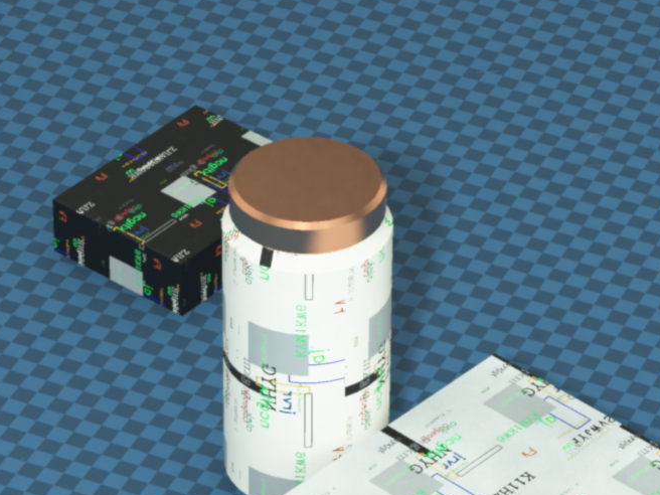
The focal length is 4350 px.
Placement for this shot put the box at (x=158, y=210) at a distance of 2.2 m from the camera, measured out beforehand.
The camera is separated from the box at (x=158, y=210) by 2.2 m.
